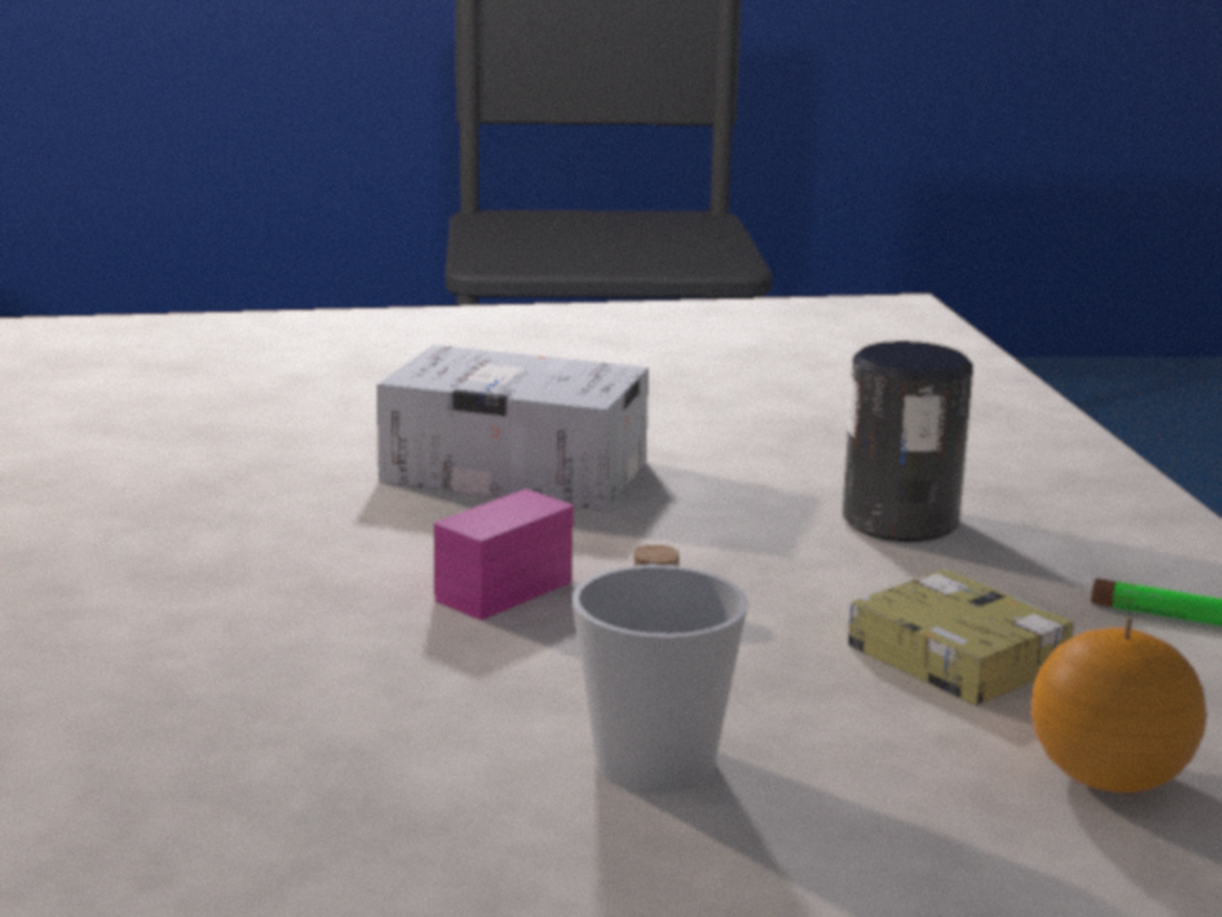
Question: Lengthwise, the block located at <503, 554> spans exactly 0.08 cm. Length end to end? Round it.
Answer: That 0.08 cm doesn't fit this picture. I'd estimate 0.08 m.

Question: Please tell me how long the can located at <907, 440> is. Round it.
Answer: 0.13 m

